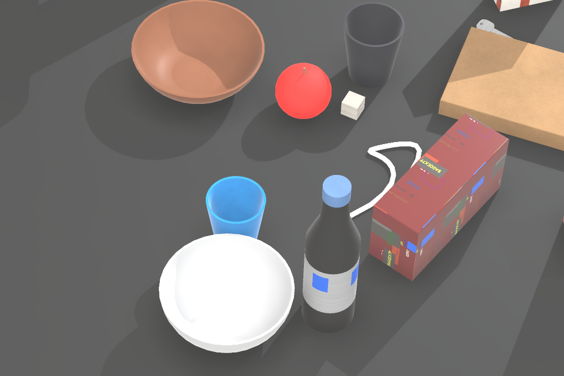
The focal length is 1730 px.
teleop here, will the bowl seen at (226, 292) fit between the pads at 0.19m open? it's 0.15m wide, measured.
Yes
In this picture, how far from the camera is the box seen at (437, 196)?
1.99m
